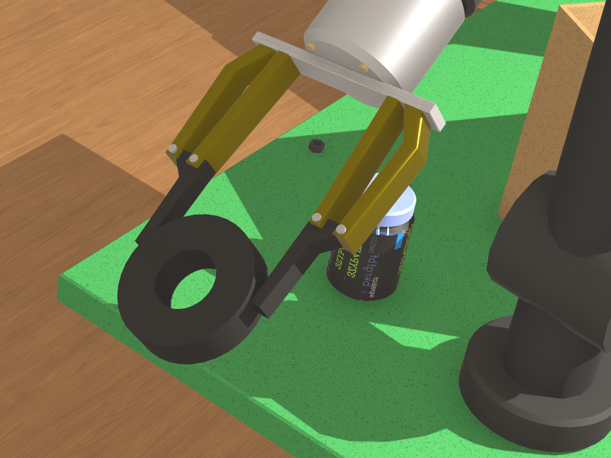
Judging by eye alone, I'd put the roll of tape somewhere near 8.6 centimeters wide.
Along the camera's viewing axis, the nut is 154.2 centimeters out.
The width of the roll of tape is 7.1 centimeters.
